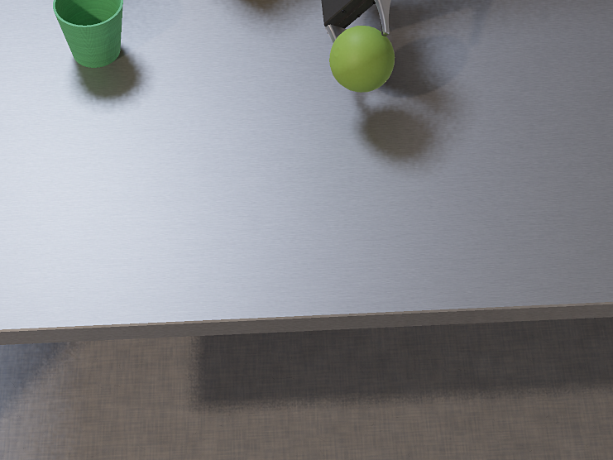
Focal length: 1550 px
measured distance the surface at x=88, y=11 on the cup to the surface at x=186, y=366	0.7 metres.
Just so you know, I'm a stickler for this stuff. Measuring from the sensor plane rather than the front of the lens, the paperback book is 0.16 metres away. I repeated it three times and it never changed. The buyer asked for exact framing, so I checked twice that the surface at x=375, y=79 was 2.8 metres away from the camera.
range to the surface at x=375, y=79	2.8 metres.
